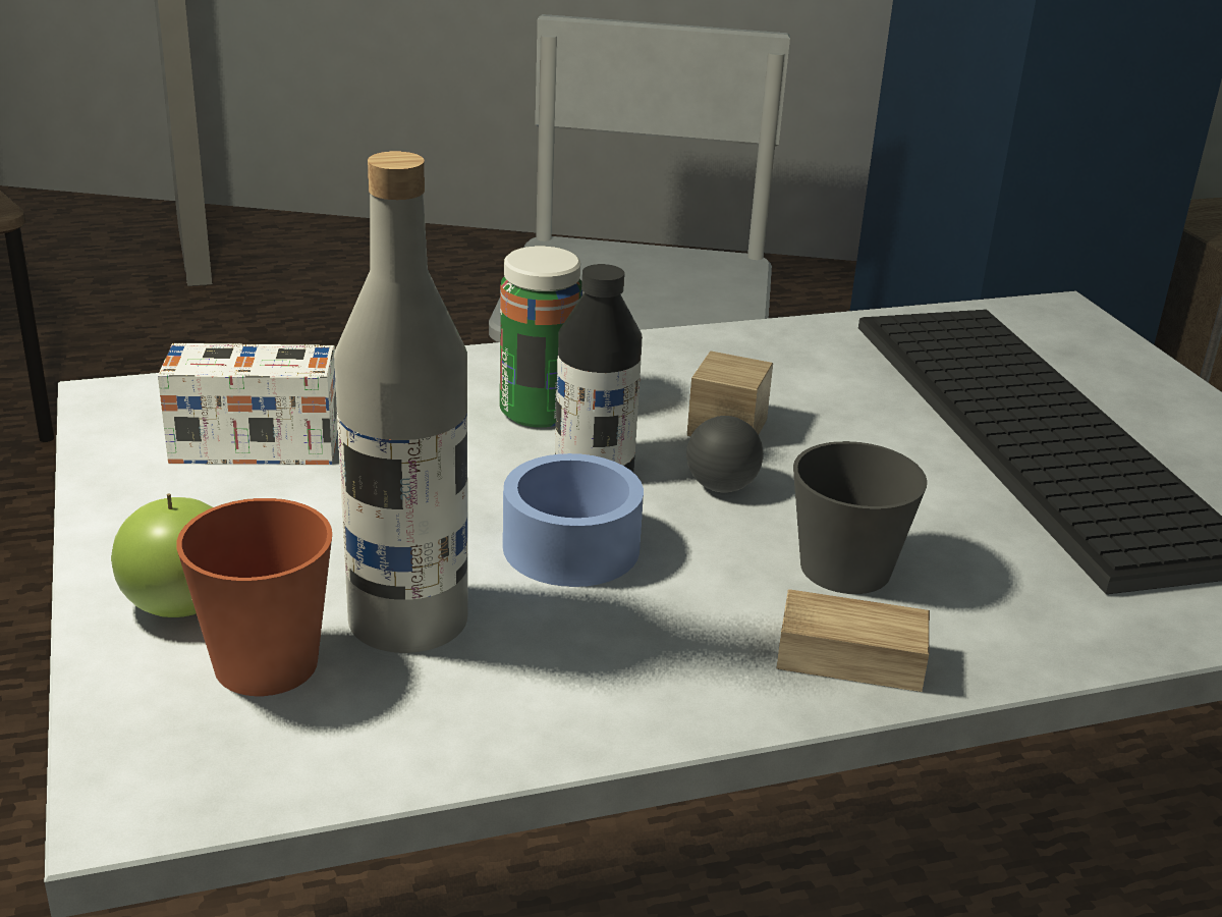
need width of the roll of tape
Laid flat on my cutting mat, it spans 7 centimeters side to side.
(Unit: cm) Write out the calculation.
Physical span ≈ 7.0 cm, as given
No estimate is needed, so the answer is 7.0 cm.
